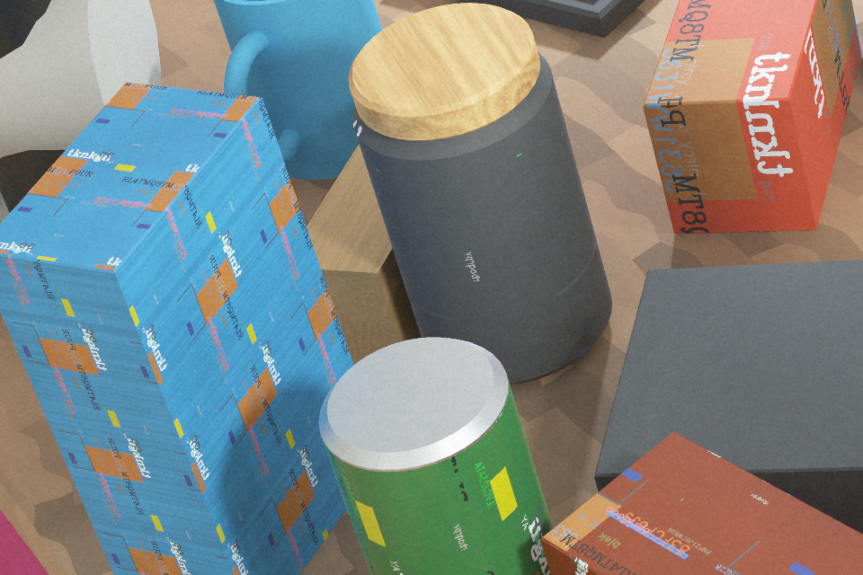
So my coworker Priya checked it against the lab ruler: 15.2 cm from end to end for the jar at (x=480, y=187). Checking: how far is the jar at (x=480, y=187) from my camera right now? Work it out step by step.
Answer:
True size = 15.2 cm (your figure)
Edge pixels: (424, 10), (539, 377)
Size in pixels = √((539 − 424)² + (377 − 10)²) = 385 px
Focal length ≈ 2940 px
Depth = focal length × true size / size in pixels = 2940 × 15.2 / 385 = 116.1 cm
